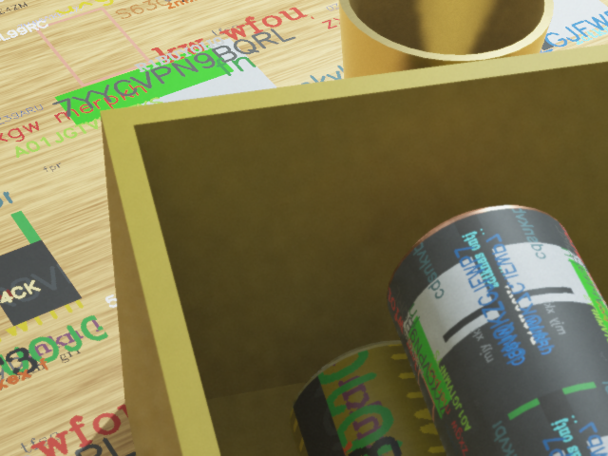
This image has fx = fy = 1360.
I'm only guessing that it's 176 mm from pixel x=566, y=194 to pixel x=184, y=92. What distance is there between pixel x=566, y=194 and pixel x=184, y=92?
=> 194 mm
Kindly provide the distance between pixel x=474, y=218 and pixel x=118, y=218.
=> 92 mm
